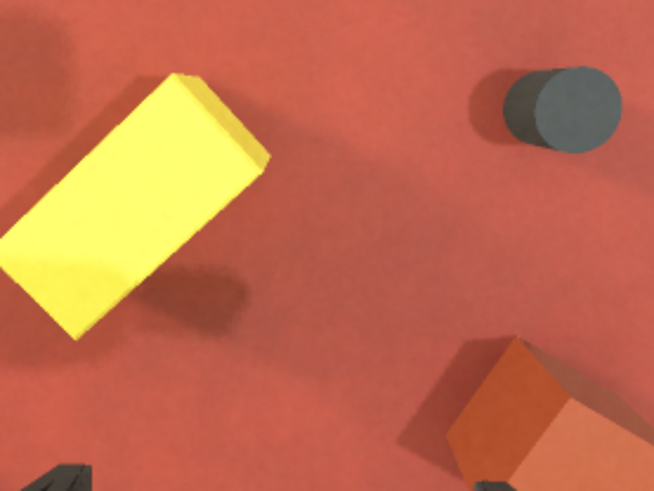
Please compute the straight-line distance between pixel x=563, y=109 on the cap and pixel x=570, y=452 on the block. 109 mm
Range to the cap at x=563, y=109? 197 mm
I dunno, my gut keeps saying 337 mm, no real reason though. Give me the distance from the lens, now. 197 mm
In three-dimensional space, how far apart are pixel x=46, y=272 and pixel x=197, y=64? 90 mm
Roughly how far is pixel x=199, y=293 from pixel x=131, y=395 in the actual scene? 52 mm
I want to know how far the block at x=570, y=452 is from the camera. 205 mm
